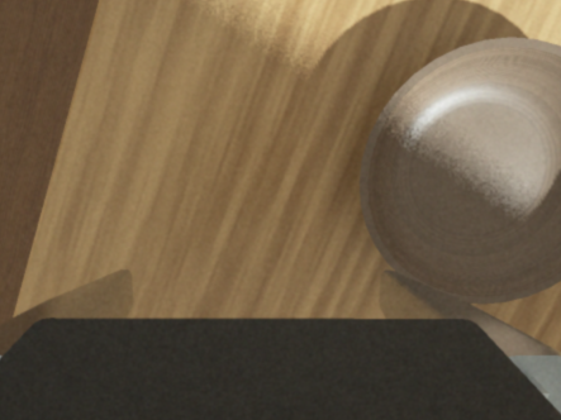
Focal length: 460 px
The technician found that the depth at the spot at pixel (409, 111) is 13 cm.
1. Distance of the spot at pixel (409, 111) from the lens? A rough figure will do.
13 cm
